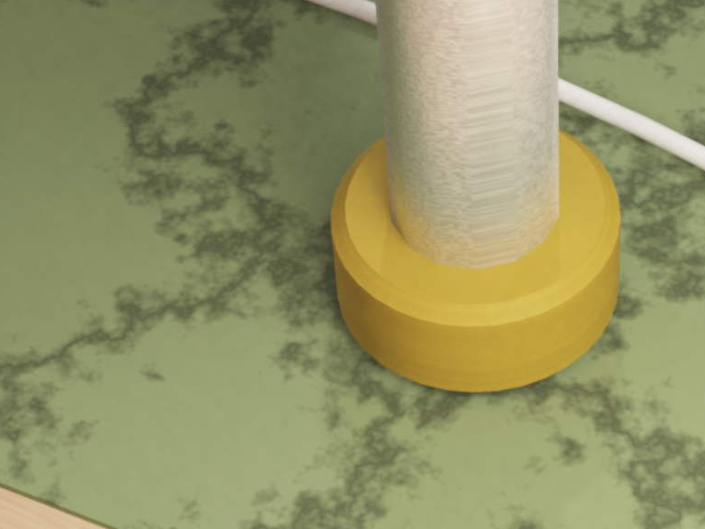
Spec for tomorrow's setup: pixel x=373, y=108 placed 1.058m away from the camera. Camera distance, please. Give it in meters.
0.814

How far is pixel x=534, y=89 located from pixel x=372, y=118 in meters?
0.131

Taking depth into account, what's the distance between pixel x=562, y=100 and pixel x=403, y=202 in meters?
0.103

